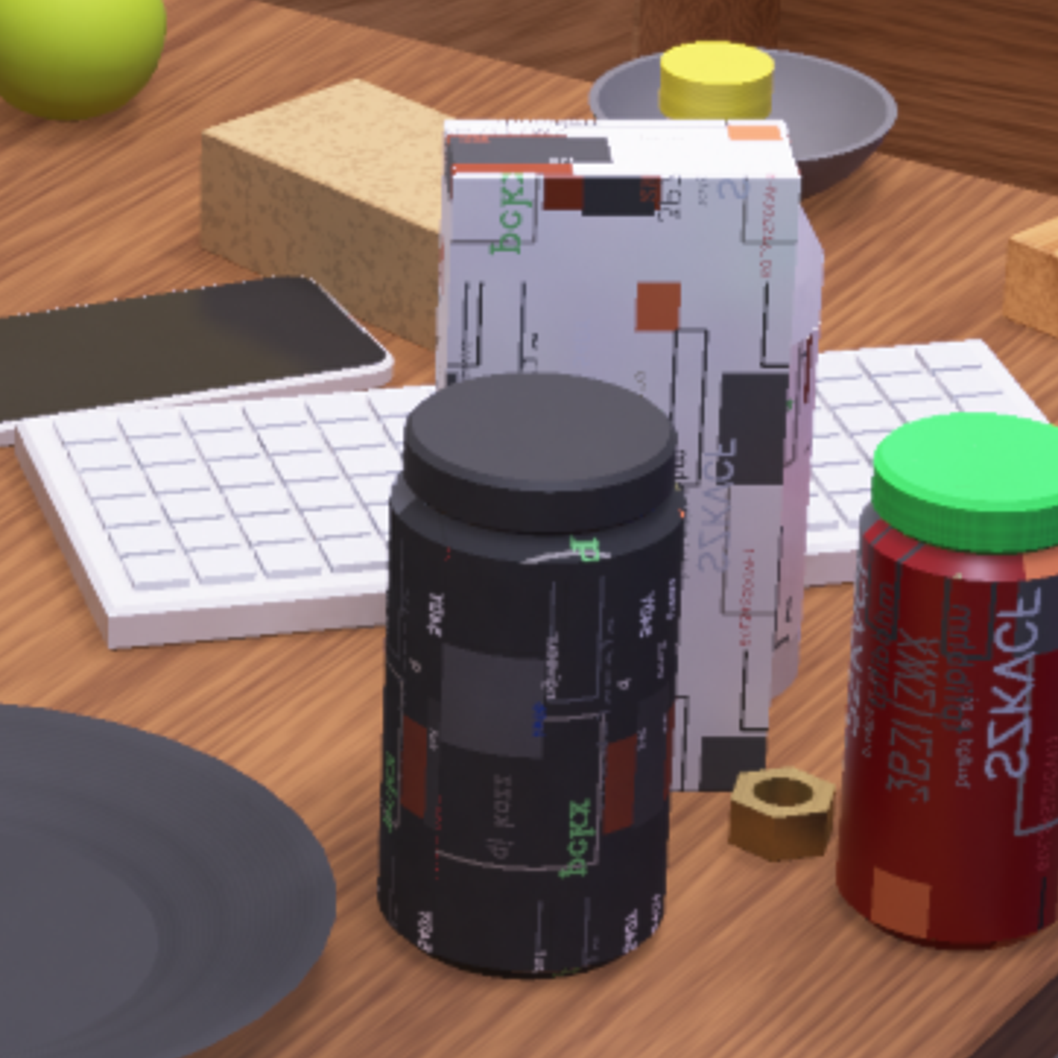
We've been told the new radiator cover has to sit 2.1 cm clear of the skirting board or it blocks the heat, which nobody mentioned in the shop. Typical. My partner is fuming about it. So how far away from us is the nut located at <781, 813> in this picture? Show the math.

Actual size: about 2.7 cm
Edge pixels: (730, 809), (832, 819)
Size in the image = sqrt((832 - 730)^2 + (819 - 809)^2) = 102 px
Focal length: about 6560 px
Distance = focal length * actual size / size in the image = 6560 * 2.7 / 102 = 173.6 cm
